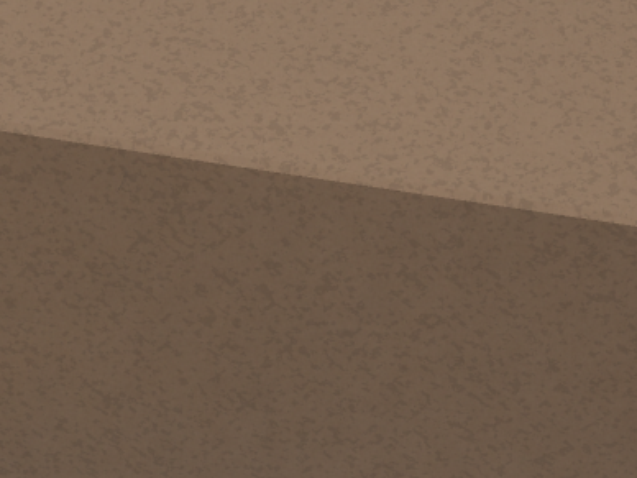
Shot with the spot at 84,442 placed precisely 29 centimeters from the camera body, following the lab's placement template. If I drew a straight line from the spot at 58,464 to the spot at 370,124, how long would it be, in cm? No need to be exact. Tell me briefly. Straight line: 6 centimeters.
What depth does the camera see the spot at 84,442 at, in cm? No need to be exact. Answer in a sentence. The answer is 29 centimeters.
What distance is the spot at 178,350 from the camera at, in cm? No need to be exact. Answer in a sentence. That's 28 centimeters.
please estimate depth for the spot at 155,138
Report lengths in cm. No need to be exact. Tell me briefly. 26 centimeters from the camera.
